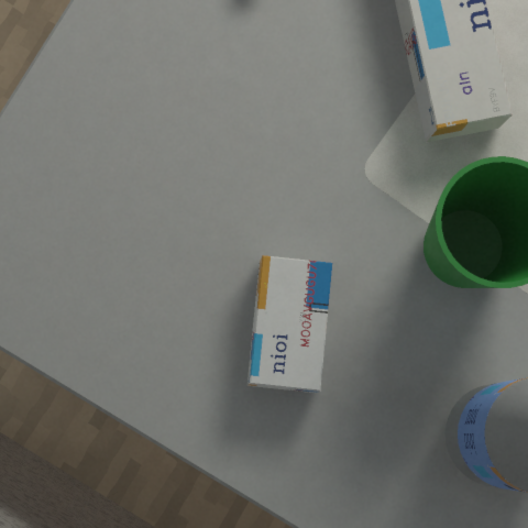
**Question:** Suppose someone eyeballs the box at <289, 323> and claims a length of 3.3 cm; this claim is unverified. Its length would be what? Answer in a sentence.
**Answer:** Along its longest axis, the box at <289, 323> measures 7.4 cm.

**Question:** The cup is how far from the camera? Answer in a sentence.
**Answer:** Measured from the camera, the cup is 89.8 cm away.

